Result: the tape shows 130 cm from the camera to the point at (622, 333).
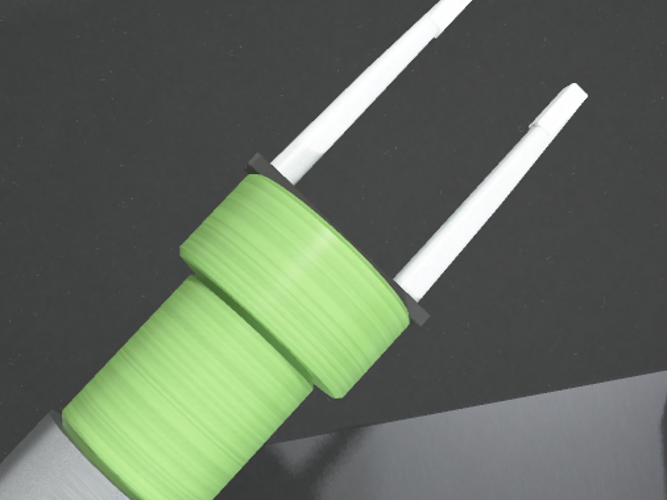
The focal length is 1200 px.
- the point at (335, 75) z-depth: 136 cm
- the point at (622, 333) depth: 130 cm
